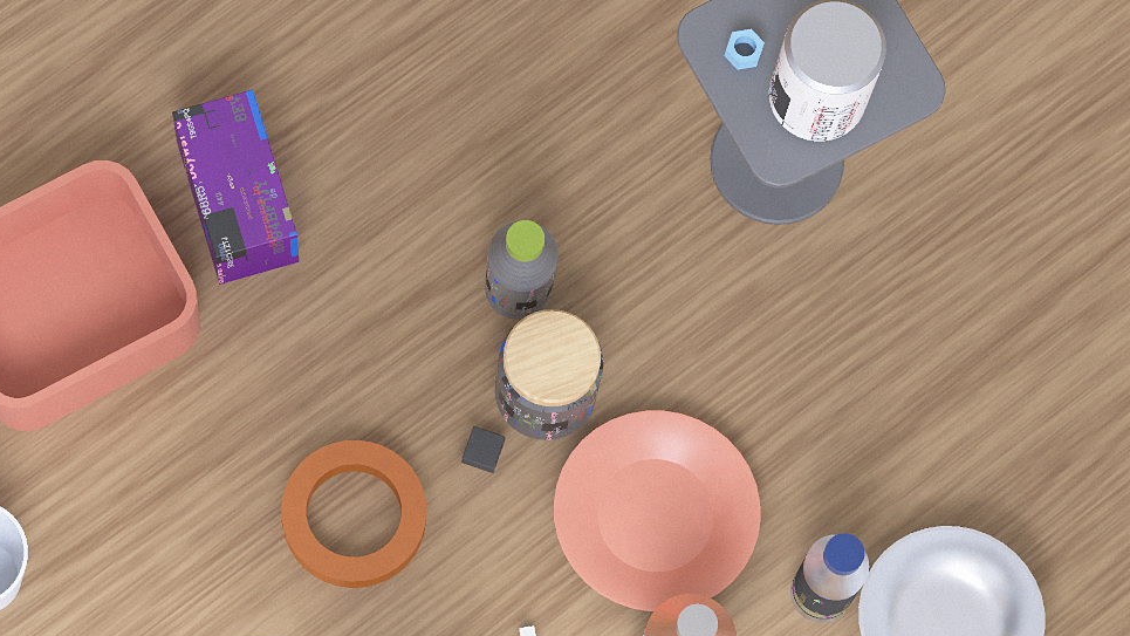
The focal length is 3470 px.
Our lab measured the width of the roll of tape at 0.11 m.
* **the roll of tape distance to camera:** 2.66 m
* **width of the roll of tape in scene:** 0.11 m
